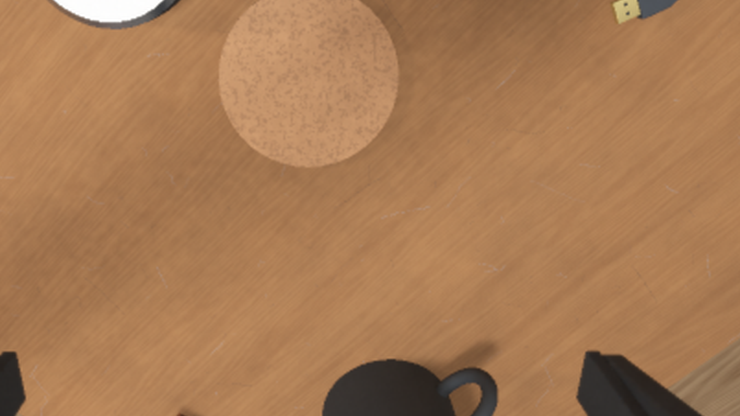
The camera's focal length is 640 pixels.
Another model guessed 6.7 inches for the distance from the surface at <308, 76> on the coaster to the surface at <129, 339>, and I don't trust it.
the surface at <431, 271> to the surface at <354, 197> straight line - 2.8 inches
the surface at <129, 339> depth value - 16.1 inches
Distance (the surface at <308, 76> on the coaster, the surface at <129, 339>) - 8.3 inches
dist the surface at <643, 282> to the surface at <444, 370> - 5.5 inches
